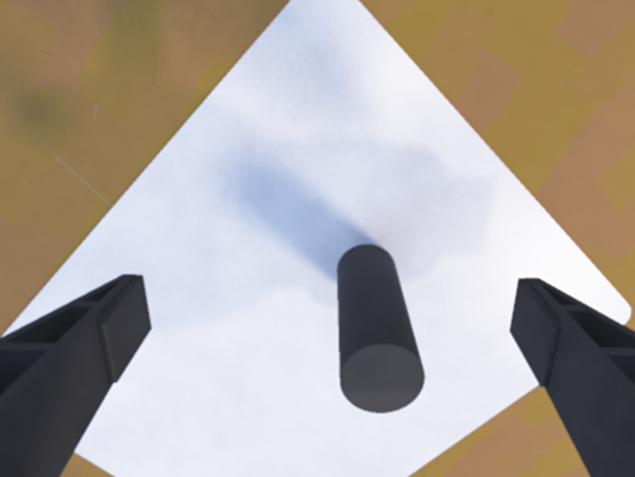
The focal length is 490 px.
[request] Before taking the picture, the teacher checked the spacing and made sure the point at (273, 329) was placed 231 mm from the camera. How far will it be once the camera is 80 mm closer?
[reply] 151 mm
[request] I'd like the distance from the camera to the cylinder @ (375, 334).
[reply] 150 mm
